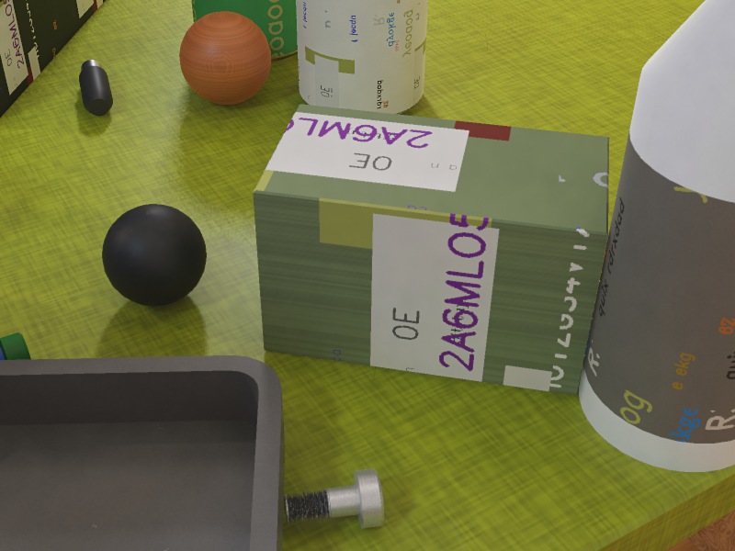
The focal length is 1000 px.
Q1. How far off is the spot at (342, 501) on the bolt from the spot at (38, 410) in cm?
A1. 11.9

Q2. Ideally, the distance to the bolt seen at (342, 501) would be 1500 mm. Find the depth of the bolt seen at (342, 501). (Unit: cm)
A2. 32.7

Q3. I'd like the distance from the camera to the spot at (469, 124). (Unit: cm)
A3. 39.5

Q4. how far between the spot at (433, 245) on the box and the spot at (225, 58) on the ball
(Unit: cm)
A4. 22.7

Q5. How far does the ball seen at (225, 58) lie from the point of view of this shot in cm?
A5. 53

